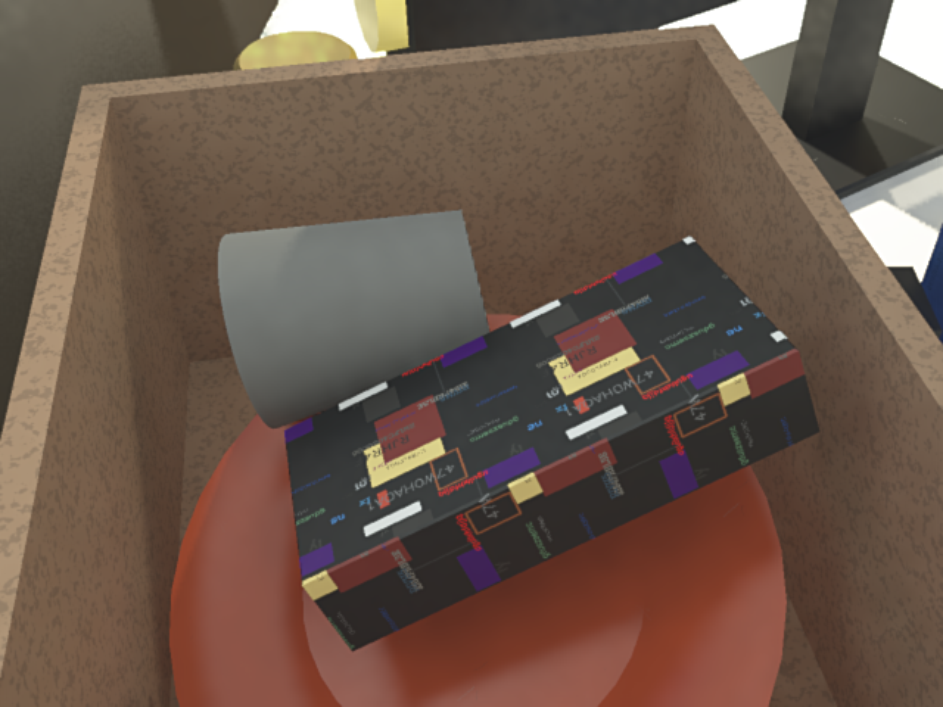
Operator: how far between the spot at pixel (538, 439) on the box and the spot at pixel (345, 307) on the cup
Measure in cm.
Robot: That's roughly 9.2cm.
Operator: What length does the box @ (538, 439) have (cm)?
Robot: 17.1cm, roughly.
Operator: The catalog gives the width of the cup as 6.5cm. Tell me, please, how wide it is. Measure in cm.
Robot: 6.5cm wide.
